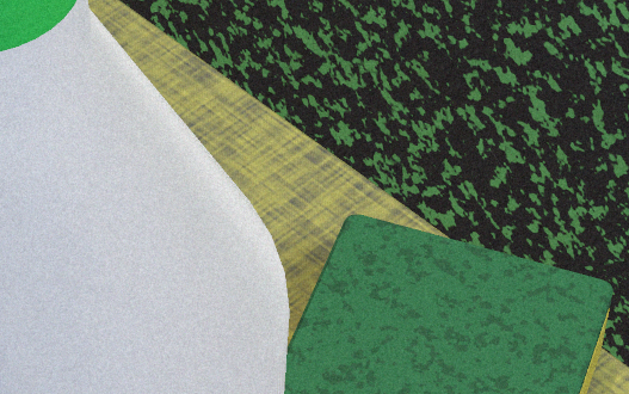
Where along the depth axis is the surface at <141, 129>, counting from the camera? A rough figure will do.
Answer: approx. 34 centimeters
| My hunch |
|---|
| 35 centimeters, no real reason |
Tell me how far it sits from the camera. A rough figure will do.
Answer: approx. 34 centimeters
